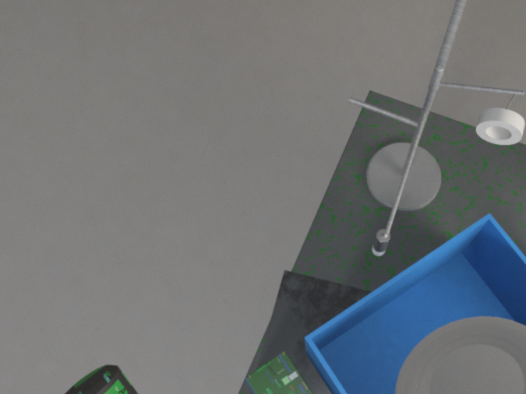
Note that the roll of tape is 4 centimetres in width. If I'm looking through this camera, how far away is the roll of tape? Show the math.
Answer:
Actual size ≈ 4.0 cm (from the question)
Edge pixels: (478, 120), (522, 131)
Size in the image = √((522 − 478)² + (131 − 120)²) = 45 px
Focal length ≈ 620 px
Depth = focal length × actual size / size in the image = 620 × 4.0 / 45 = 55.1 cm
